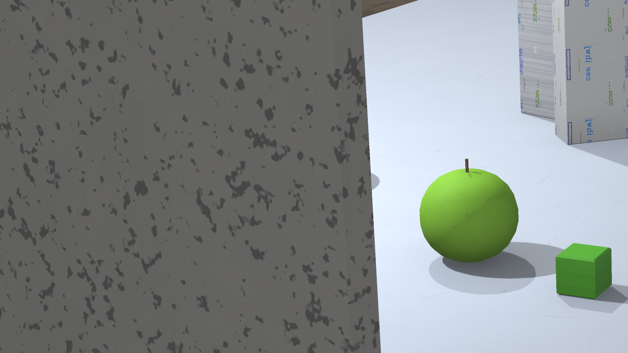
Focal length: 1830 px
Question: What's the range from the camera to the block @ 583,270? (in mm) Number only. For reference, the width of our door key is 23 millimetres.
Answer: 1302

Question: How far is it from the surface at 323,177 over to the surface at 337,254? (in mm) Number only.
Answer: 36

